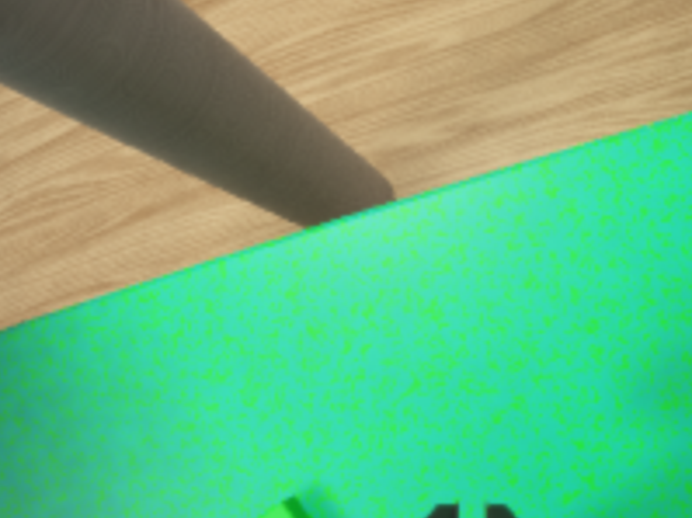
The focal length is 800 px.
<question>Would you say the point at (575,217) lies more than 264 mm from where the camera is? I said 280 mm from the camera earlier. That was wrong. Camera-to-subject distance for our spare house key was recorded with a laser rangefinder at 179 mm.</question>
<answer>no</answer>
